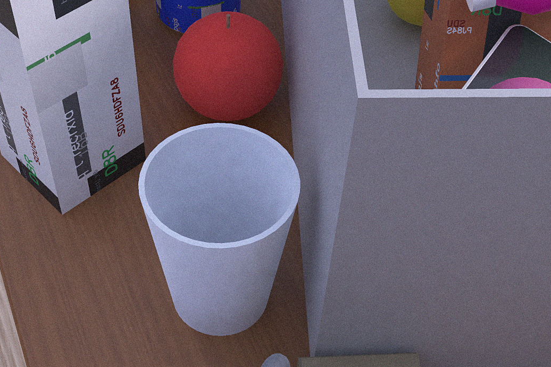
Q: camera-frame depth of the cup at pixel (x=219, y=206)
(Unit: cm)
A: 50.4
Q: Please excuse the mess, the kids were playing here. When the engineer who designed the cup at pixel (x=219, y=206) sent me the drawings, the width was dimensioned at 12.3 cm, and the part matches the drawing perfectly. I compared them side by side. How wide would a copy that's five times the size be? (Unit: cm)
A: 61.5
